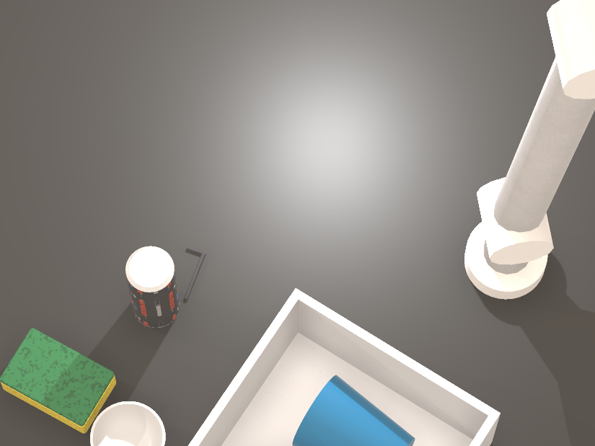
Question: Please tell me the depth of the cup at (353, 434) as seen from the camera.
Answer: 253 cm

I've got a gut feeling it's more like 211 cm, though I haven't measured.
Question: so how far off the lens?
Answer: 253 cm

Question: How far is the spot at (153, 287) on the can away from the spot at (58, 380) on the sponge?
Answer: 16 cm

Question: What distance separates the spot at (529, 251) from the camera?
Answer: 255 cm

